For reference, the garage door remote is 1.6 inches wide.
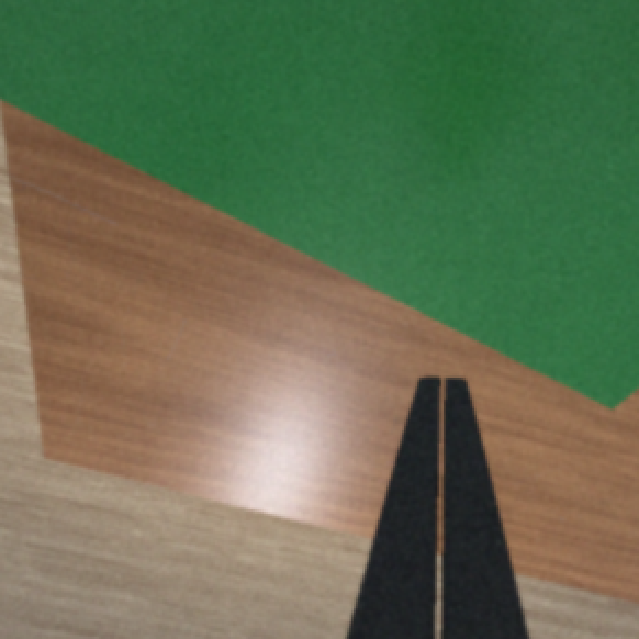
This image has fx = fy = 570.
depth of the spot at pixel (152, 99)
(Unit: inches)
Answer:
8
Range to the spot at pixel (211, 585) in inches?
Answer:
83.1
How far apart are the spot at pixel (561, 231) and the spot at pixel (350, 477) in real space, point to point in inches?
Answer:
7.4
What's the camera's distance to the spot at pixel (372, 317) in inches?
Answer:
9.7
